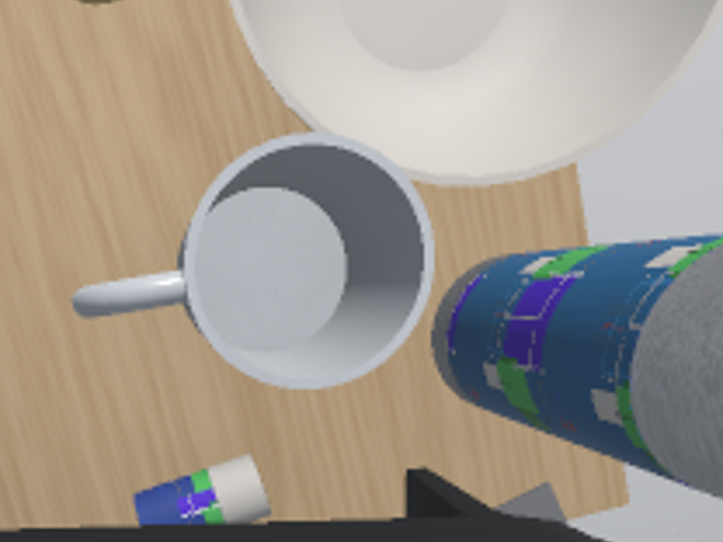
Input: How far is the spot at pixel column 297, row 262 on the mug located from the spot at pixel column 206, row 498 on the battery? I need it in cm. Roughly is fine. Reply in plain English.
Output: 10 centimeters or so.
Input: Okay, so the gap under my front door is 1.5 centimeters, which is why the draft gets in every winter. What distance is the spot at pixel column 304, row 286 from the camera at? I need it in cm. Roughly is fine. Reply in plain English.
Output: 27 centimeters or so.
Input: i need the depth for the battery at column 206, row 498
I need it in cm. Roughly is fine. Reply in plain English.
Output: Close to 24 centimeters.
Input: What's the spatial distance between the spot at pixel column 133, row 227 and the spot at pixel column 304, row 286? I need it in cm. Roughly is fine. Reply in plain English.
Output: roughly 7 centimeters
